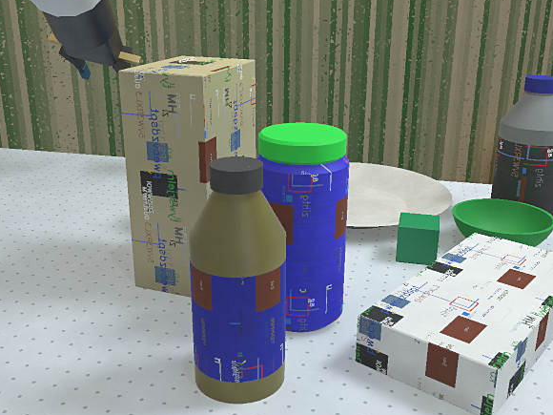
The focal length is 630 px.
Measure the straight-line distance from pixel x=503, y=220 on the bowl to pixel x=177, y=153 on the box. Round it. around 0.34 metres
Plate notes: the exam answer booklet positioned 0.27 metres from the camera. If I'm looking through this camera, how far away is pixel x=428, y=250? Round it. around 0.54 metres
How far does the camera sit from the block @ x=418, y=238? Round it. around 0.54 metres
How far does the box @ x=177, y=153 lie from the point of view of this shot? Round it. around 0.45 metres
